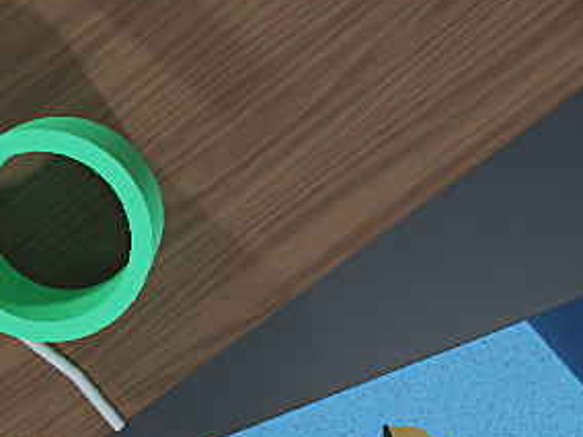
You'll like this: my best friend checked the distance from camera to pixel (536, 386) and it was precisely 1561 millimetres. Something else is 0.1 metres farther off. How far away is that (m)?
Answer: 1.661
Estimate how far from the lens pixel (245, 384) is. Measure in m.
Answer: 0.552
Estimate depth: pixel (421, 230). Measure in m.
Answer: 0.535
